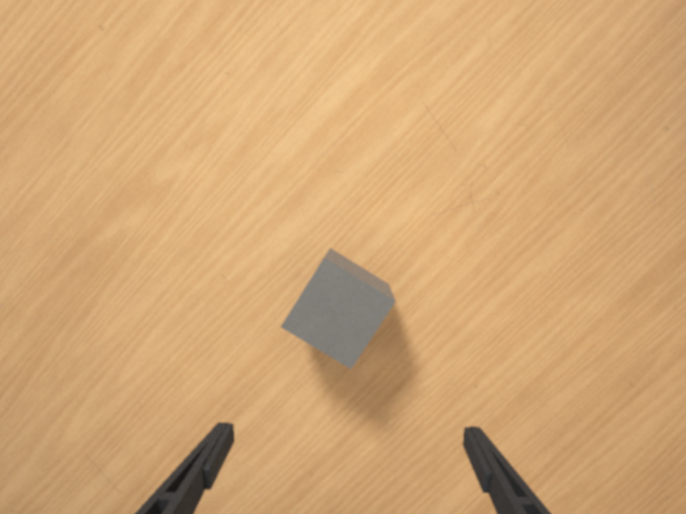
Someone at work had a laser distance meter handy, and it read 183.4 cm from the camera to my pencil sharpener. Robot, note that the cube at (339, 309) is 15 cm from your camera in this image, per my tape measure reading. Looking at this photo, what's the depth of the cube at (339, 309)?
15 cm
